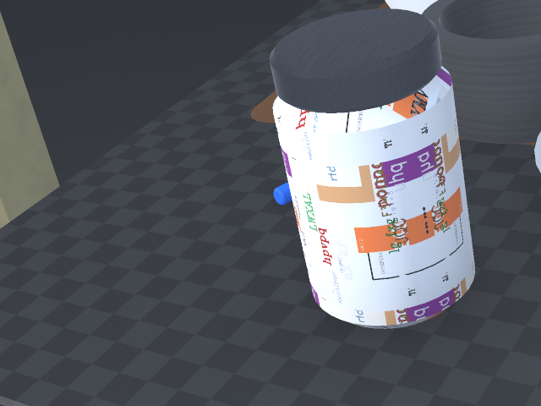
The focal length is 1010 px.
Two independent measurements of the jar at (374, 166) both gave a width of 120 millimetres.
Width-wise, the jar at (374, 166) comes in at 120 millimetres.
